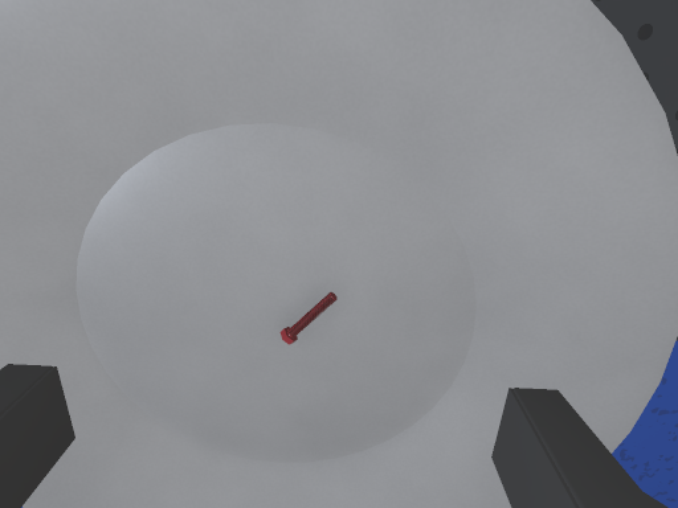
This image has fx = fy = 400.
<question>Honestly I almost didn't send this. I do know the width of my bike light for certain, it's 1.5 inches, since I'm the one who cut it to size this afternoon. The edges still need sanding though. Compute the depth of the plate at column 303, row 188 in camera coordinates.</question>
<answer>about 4 inches</answer>
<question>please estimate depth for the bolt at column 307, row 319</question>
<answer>about 4.5 inches</answer>
